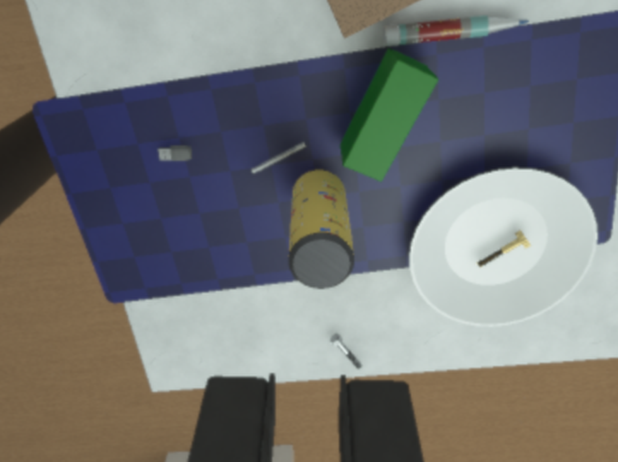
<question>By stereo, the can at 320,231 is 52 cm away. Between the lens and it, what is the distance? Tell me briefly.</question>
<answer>The depth is 52 cm.</answer>
